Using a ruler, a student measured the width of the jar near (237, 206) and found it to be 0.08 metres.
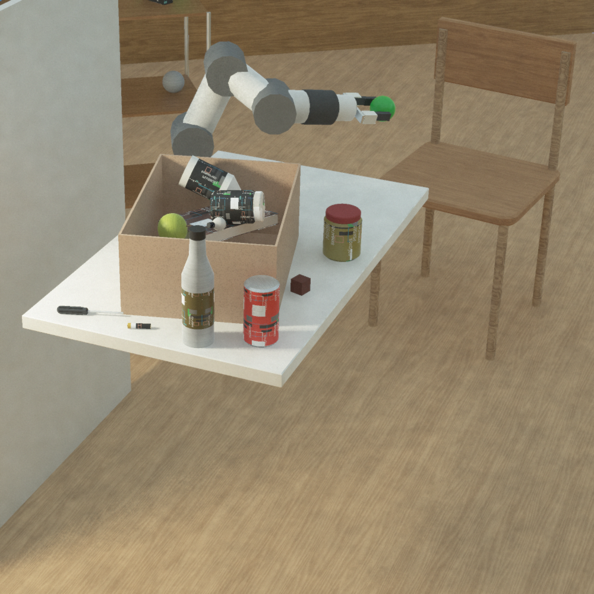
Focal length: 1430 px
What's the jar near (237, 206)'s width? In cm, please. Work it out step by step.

Real size = 8.0 cm, as given
There's nothing to calculate: the width is 8.0 cm.
